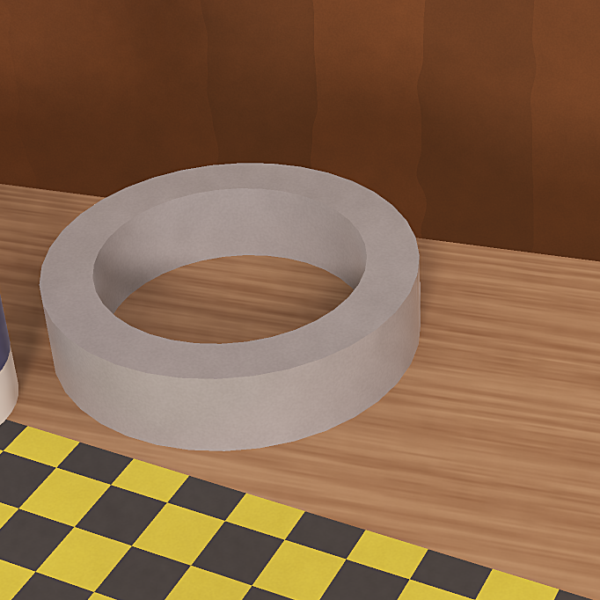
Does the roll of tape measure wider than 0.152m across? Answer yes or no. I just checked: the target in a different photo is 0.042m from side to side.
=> No.
